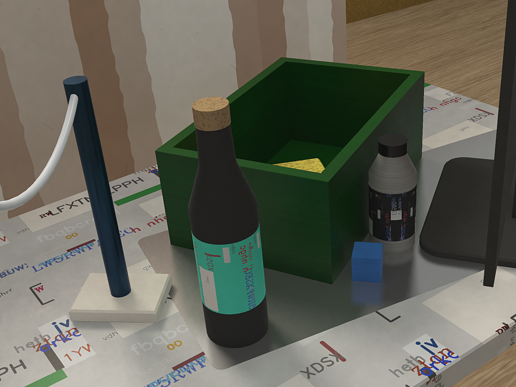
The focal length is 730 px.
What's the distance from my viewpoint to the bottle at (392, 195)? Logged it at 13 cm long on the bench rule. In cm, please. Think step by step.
True span = 13.0 cm, as given
Endpoints: (392, 133), (392, 253)
Apparent span = 253 - 133 = 120 px
Depth = focal length * true span / apparent span = 730 * 13.0 / 120 = 79.1 cm
